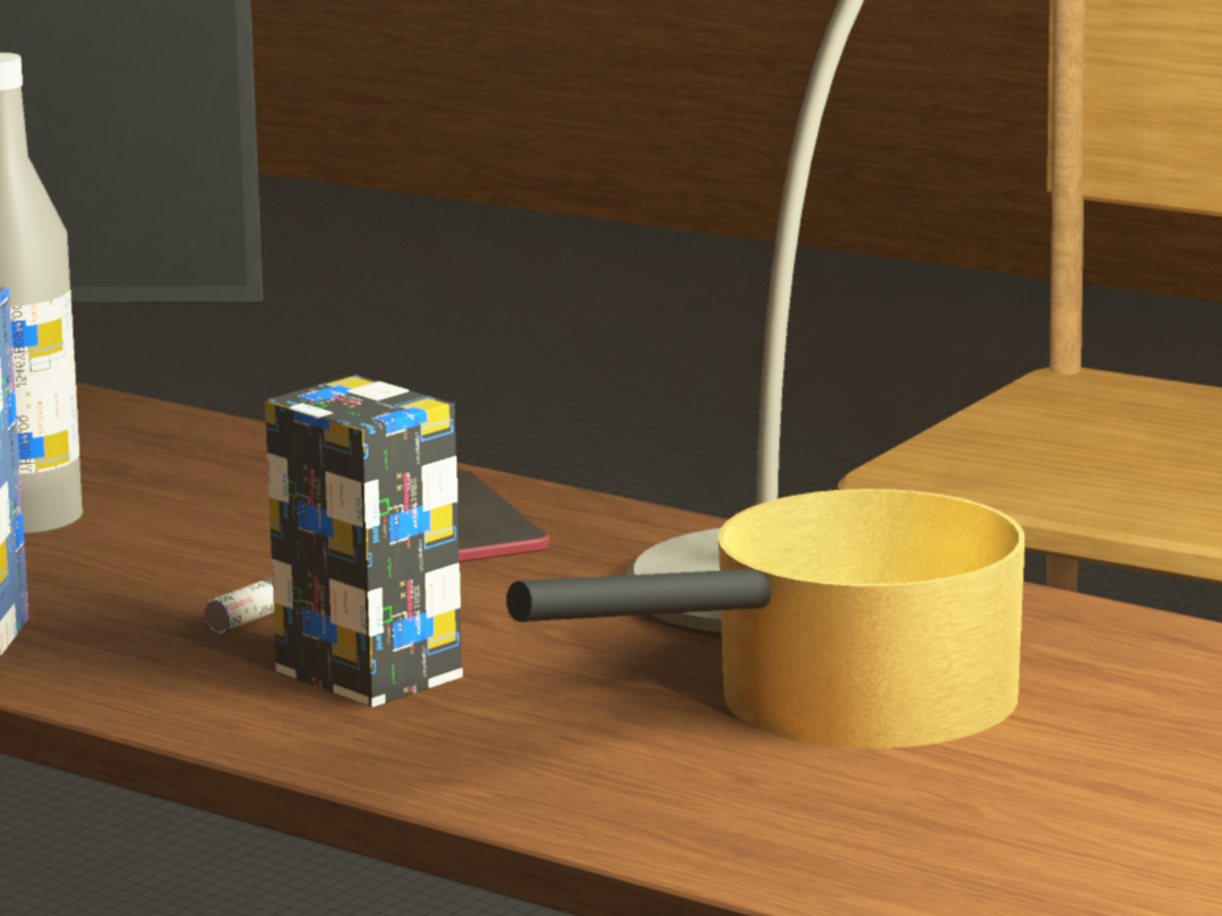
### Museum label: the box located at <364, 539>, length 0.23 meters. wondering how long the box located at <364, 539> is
0.23 meters end to end.

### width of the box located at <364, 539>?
0.13 meters

